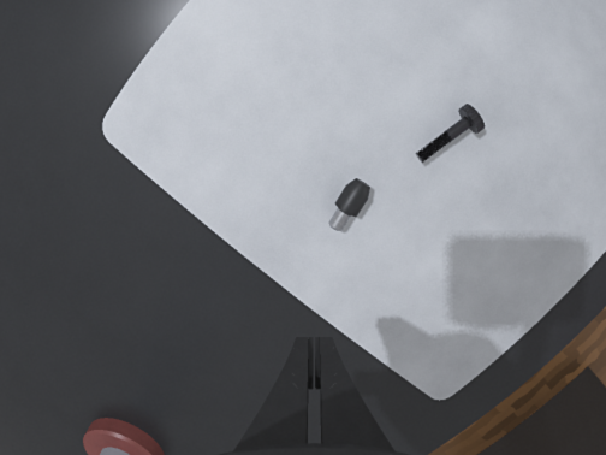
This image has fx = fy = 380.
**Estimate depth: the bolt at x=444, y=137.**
Approximately 21.9cm

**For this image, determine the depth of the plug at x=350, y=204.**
Approximately 23cm

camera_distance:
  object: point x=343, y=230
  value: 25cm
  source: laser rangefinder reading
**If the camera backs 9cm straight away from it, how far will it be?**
34cm

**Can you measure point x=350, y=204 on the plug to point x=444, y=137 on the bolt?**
Approximately 7cm

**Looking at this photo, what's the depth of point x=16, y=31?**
Approximately 20.7cm

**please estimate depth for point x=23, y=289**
Approximately 27.5cm

